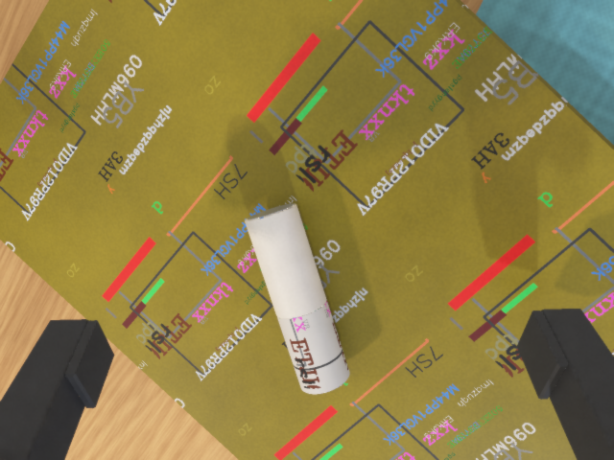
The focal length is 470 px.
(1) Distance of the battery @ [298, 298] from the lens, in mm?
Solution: 119
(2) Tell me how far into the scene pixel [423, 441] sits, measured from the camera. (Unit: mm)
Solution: 137
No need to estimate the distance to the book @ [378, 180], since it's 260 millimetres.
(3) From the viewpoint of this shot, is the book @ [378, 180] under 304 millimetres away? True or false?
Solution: True
